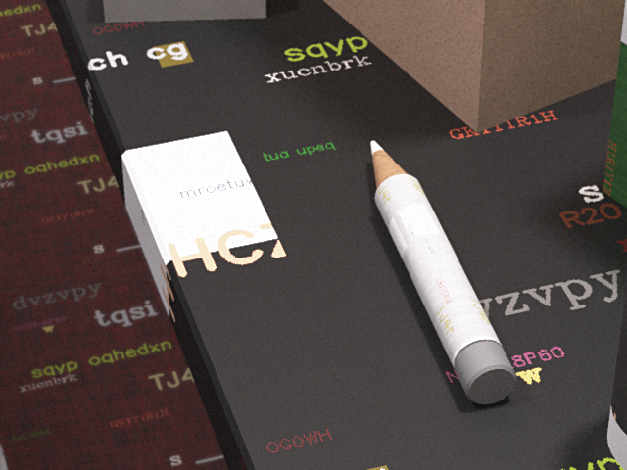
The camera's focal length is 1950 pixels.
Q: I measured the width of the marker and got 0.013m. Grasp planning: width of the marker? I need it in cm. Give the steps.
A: Physical size = 1.3 cm (as stated)
There's nothing to calculate: the width is 1.3 cm.
